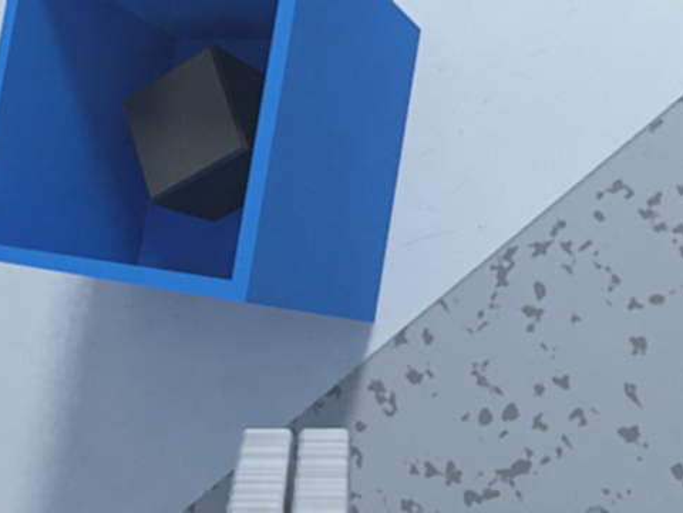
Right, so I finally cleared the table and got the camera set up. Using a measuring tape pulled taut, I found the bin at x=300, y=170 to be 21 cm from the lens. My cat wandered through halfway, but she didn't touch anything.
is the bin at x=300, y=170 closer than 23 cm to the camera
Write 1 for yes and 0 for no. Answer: 1
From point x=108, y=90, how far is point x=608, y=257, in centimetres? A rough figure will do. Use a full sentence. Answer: The straight-line distance between point x=108, y=90 and point x=608, y=257 is 15 cm.
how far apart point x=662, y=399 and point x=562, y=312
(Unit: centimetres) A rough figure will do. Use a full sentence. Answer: The straight-line distance between point x=662, y=399 and point x=562, y=312 is 3 cm.
